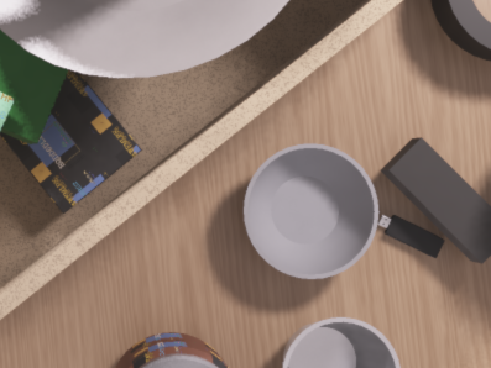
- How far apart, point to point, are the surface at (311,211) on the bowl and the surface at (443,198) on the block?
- 9.3 cm.
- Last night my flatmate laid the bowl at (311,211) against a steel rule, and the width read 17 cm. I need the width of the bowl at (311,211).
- 17 cm.
